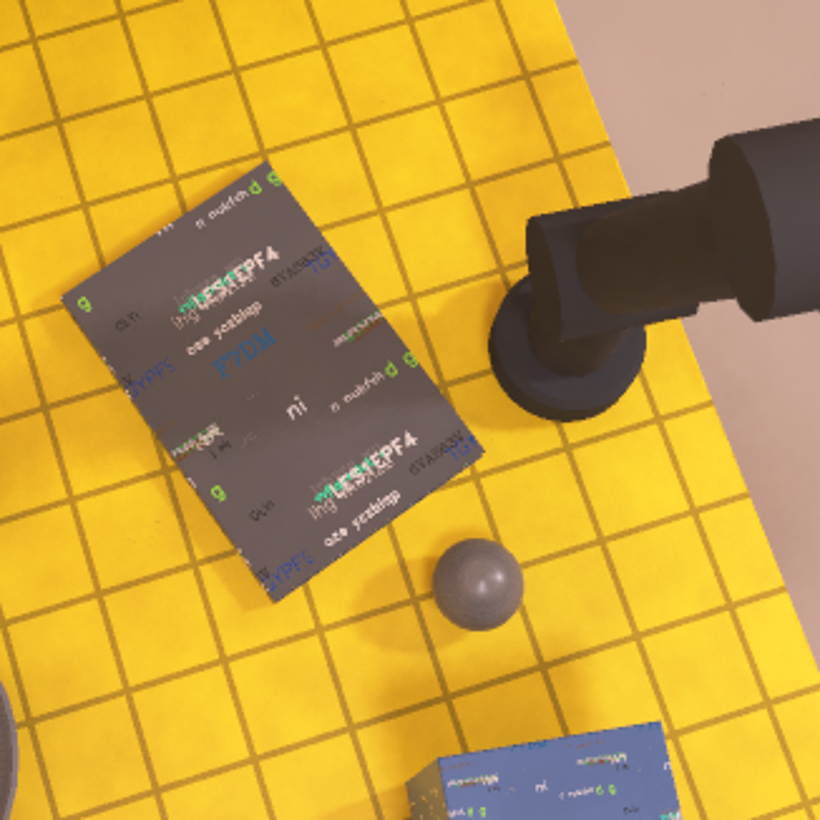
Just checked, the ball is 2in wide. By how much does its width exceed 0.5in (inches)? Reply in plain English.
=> That comes to 1.5in.
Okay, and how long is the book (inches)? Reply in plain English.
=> Along its longest axis, the book measures 8.8in.
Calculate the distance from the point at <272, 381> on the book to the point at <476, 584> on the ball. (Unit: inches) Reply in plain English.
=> The straight-line distance between the point at <272, 381> on the book and the point at <476, 584> on the ball is 6.9in.
